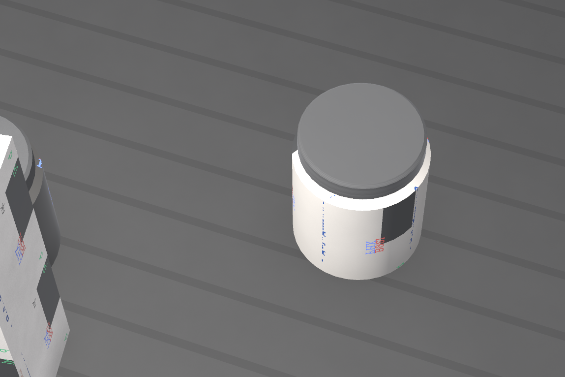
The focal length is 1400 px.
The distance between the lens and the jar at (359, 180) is 81 centimeters.
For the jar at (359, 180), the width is 8 centimeters.
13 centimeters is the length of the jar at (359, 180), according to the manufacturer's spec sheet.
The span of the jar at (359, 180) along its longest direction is 13 centimeters.
